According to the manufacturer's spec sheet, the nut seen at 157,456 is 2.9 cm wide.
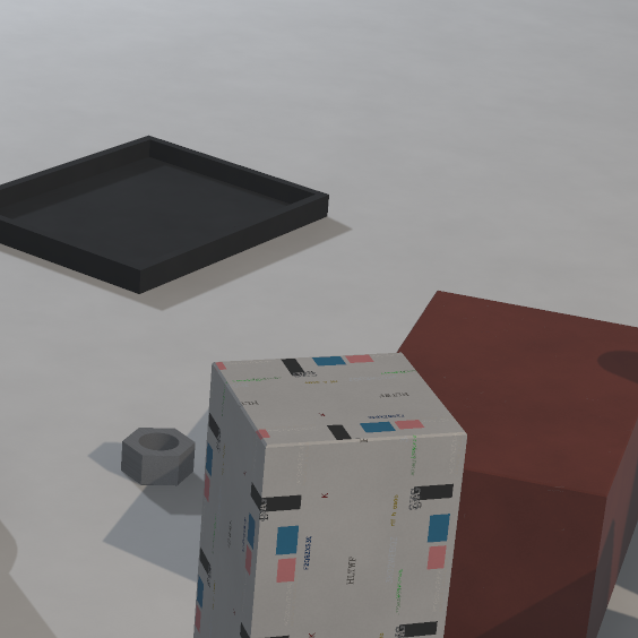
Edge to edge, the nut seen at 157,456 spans 2.9 cm.
